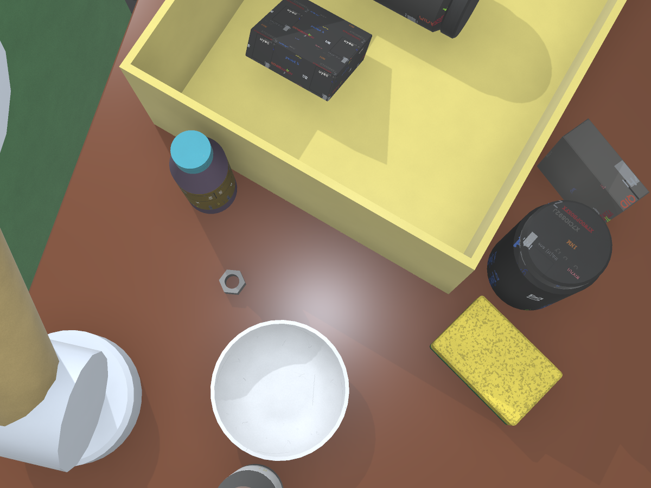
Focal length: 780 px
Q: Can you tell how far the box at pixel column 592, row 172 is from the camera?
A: About 60.5 cm
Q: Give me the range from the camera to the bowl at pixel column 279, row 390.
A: About 64.4 cm
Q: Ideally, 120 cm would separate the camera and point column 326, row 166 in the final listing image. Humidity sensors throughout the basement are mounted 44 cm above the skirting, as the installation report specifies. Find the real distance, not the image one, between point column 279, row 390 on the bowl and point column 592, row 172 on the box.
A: About 30.4 cm
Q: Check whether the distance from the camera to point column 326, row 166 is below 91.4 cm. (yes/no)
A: Yes
